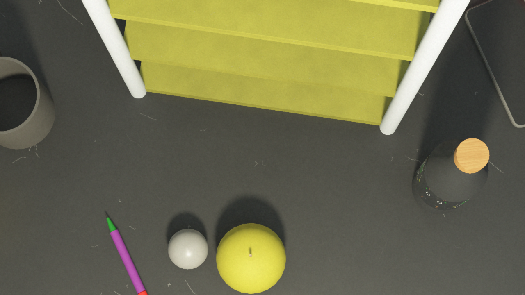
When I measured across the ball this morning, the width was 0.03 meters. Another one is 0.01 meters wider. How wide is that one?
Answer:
That comes to 0.04 meters.
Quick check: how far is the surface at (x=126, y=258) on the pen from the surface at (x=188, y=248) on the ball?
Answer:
A string stretched from the surface at (x=126, y=258) on the pen to the surface at (x=188, y=248) on the ball would measure 0.05 meters.
